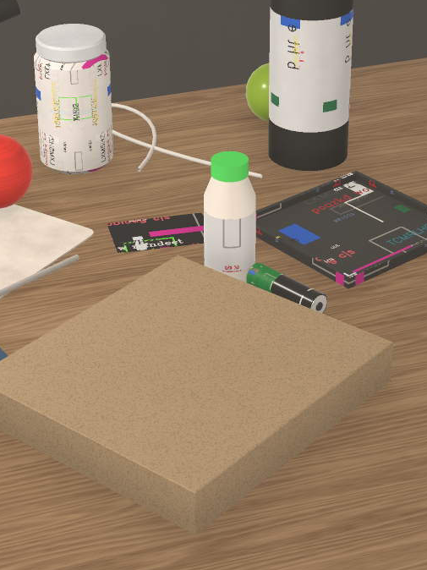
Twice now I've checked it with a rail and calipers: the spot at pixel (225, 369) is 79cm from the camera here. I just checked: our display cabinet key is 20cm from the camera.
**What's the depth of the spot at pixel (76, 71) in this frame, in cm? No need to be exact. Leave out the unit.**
100

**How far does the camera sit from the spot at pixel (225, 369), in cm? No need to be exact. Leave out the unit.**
79

